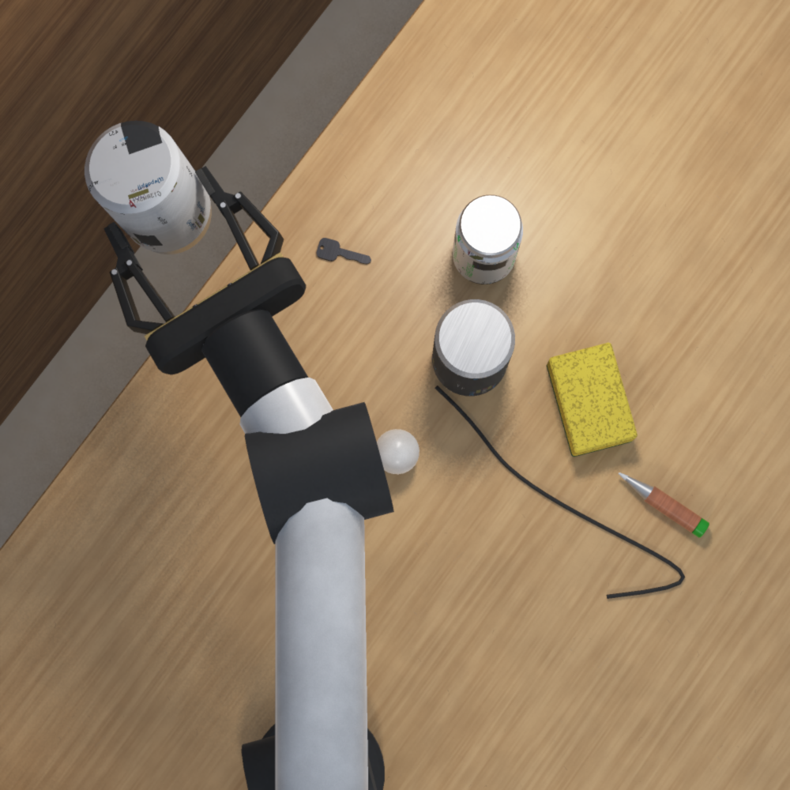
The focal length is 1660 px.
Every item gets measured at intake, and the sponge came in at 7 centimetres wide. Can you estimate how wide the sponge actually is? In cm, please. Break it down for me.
Physical span = 7.0 cm, as given
There's nothing to calculate: the width is 7.0 cm.
